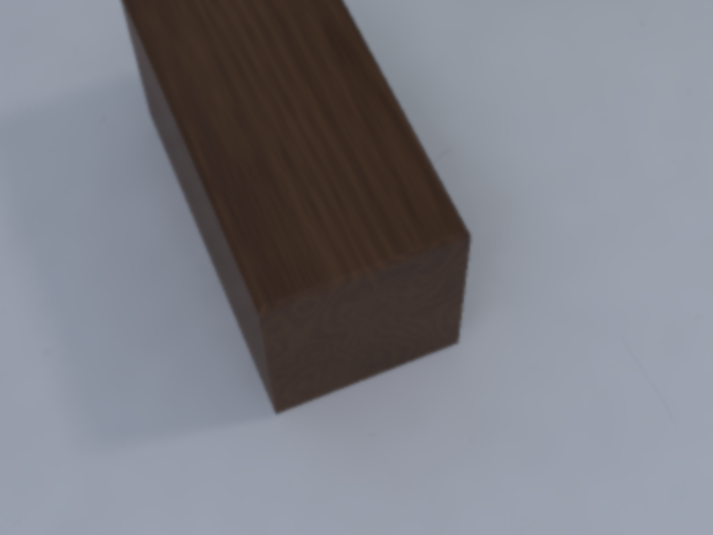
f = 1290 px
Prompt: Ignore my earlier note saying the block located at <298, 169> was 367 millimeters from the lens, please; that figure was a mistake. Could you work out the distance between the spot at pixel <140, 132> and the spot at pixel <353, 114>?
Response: Around 89 millimeters.

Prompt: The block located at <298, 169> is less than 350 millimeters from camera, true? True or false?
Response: True.

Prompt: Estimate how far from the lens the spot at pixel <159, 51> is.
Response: Around 305 millimeters.

